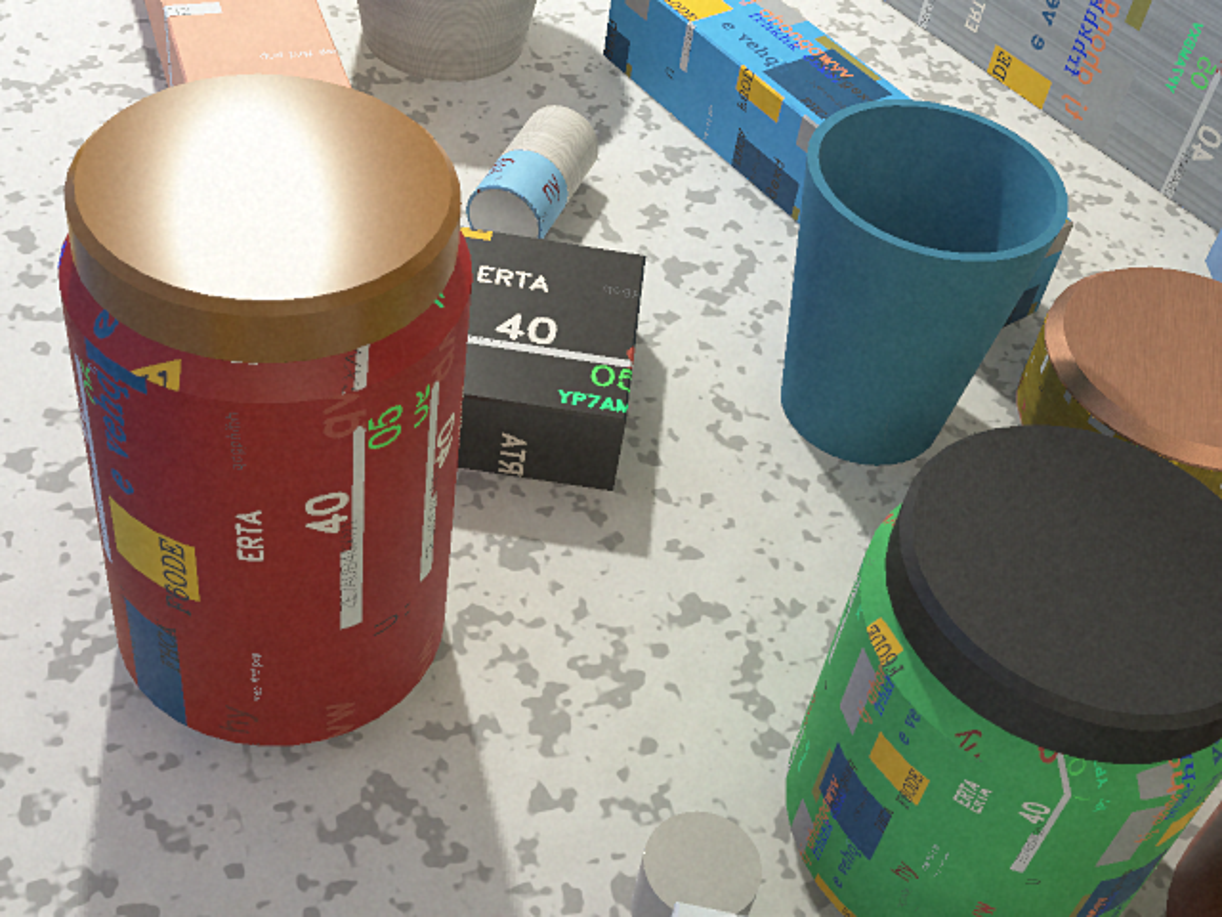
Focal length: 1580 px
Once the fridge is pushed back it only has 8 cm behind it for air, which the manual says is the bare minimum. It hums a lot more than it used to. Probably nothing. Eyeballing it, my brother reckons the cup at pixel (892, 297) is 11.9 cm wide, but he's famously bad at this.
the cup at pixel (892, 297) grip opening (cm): 6.1
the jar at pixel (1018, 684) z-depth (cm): 28.3
